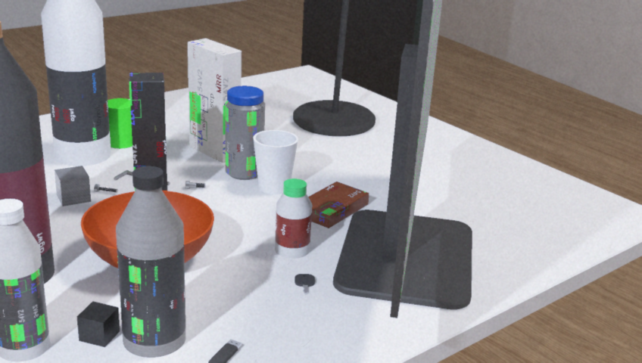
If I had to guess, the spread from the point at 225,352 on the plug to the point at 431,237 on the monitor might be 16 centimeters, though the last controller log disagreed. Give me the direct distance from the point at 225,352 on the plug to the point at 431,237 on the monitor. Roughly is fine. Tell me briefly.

Straight line: 37 centimeters.

